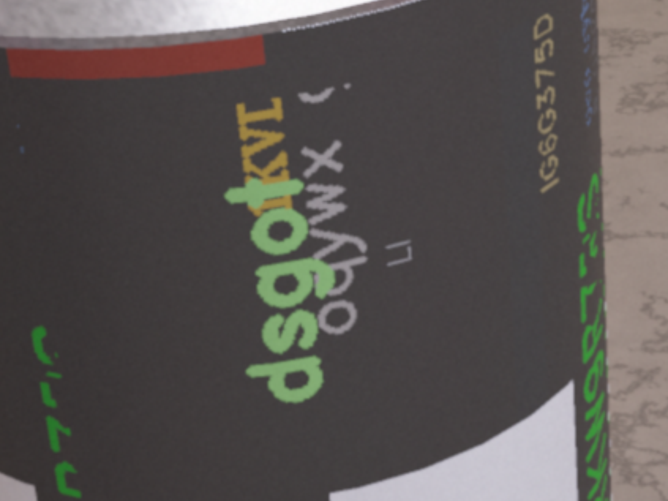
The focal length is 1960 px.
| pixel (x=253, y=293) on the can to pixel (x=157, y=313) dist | 0.9 centimeters |
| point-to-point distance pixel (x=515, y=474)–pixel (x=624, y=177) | 210.7 centimeters |
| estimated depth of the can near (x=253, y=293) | 16.6 centimeters |
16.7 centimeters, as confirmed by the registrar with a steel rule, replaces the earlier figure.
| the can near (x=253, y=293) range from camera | 16.7 centimeters |
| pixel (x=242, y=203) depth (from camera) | 16.3 centimeters |
